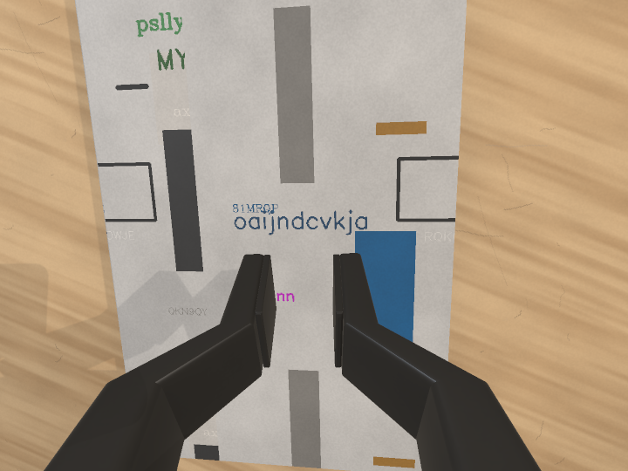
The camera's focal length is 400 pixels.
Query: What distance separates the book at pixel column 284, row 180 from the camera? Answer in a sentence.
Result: I'd say 14.6 centimetres.
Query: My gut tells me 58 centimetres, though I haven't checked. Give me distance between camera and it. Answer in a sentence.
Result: The book at pixel column 284, row 180 sits about 14.6 centimetres away.
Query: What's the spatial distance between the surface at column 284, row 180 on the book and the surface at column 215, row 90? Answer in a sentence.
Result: The distance is about 4 centimetres.
